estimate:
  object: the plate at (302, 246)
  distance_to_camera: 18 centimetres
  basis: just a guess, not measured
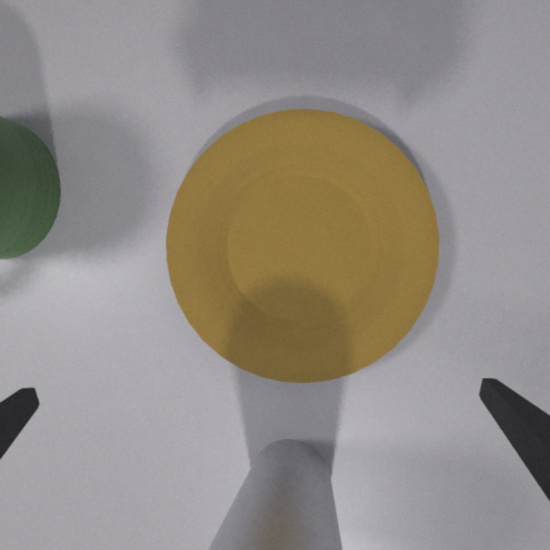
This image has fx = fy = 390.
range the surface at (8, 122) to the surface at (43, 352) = 13.6 centimetres
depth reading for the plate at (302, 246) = 21.2 centimetres
